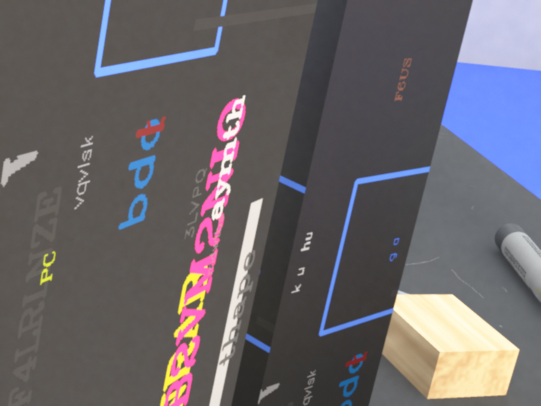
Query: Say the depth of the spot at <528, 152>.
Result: 355.4 cm
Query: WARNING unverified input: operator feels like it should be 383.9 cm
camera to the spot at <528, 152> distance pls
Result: 355.4 cm
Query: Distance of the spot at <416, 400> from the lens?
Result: 47.1 cm
